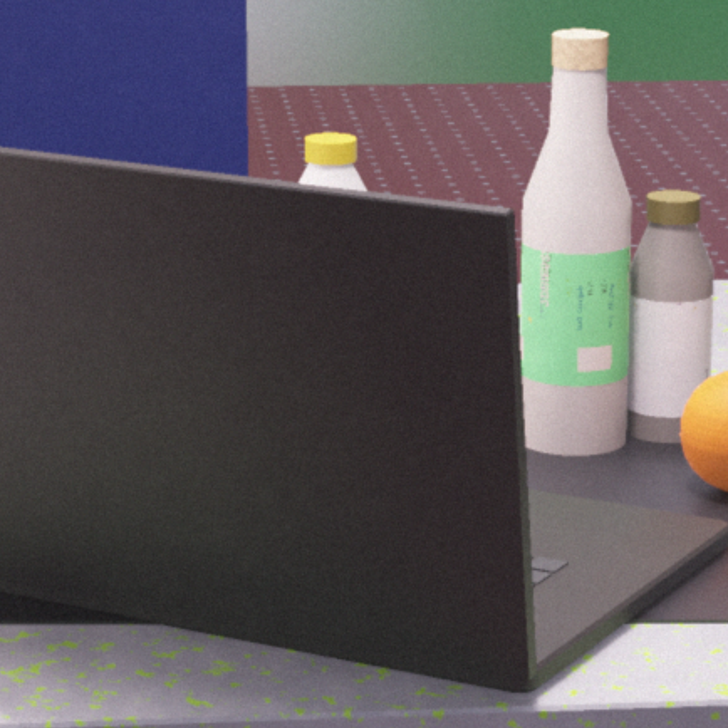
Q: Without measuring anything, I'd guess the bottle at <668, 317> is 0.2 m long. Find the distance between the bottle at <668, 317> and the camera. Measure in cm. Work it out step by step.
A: Physical span ~ 14.1 cm
Opposite edges: (667, 442), (674, 192)
Apparent span = sqrt((674 - 667)**2 + (442 - 192)**2) = 250 px
Focal length ~ 3250 px
Depth = focal length * physical span / apparent span = 3250 * 14.1 / 250 = 183.3 cm
